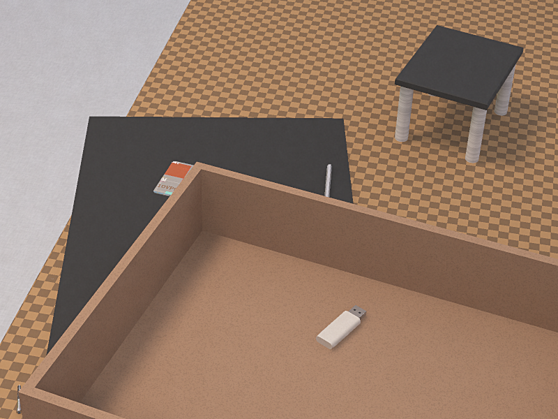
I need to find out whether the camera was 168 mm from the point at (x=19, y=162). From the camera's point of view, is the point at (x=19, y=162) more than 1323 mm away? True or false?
True.

